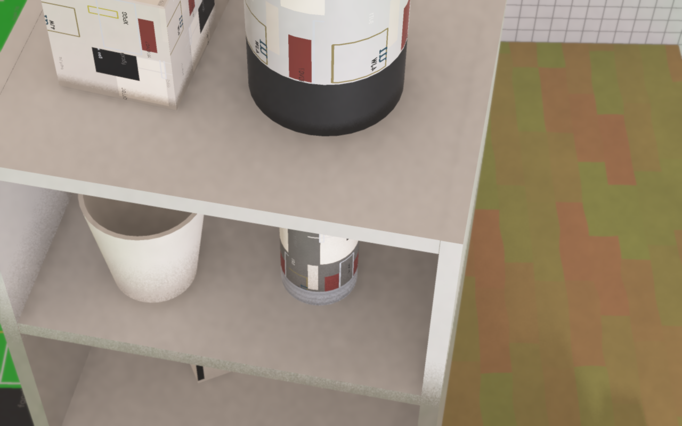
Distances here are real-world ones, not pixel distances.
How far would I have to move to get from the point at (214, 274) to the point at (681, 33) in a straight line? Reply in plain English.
The segment joining the point at (214, 274) and the point at (681, 33) has a length of 98.7 centimetres.

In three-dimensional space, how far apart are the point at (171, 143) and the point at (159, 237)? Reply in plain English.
The direct distance between the point at (171, 143) and the point at (159, 237) works out to 7.5 centimetres.

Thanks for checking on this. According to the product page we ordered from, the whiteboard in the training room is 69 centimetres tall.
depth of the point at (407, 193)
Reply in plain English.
The distance from the camera to the point at (407, 193) is 68.9 centimetres.

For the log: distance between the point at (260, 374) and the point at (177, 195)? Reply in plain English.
Between the point at (260, 374) and the point at (177, 195), the distance is 16.7 centimetres.

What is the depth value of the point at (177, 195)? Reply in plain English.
Measured from the camera, the point at (177, 195) is 68.6 centimetres away.

